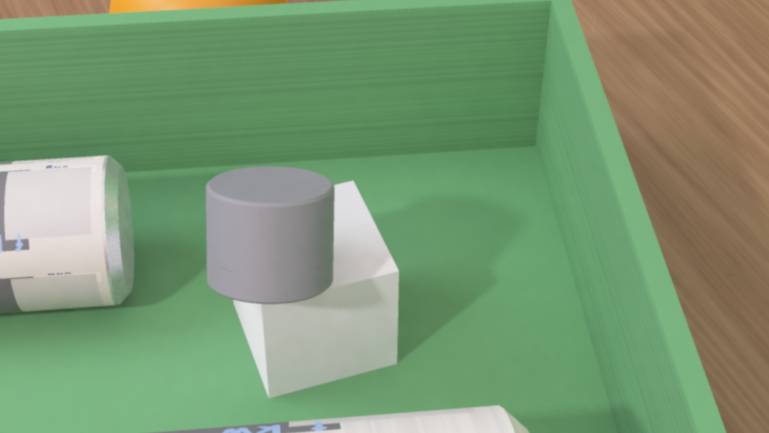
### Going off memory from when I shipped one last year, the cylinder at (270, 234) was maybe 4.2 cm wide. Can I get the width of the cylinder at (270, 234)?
3.8 cm.

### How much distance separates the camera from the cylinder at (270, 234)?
39.7 cm.

